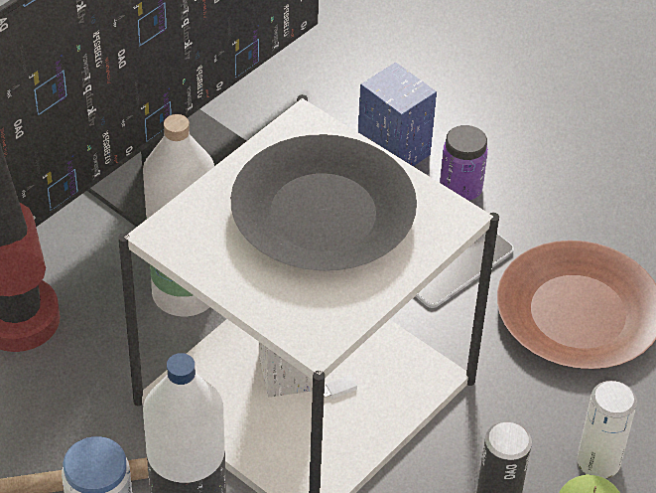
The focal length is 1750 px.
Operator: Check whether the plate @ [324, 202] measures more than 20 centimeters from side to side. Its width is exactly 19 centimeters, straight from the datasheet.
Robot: No
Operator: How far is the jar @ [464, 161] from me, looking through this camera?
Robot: 214 centimeters
